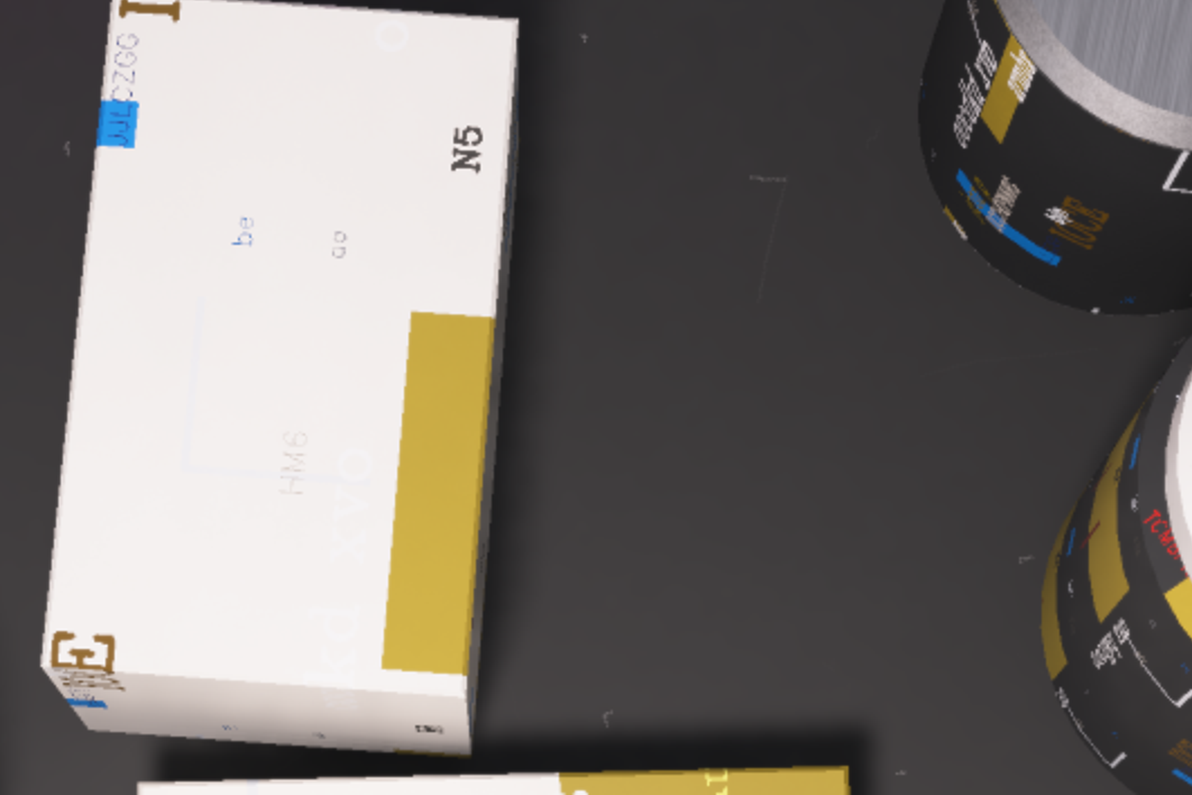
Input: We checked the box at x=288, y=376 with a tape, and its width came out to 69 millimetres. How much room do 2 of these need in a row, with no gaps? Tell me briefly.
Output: It works out to 138 millimetres.
